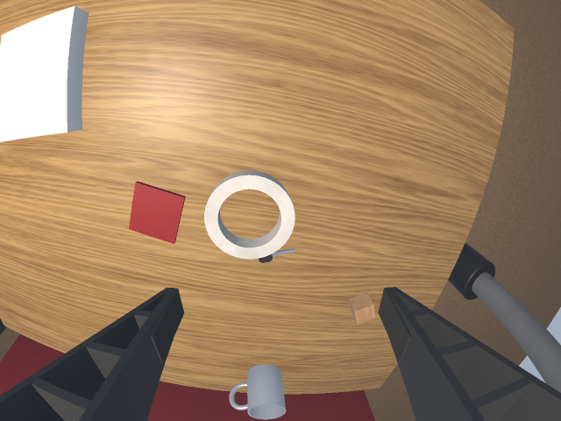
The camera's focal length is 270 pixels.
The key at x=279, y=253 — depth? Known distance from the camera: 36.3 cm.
36.3 cm
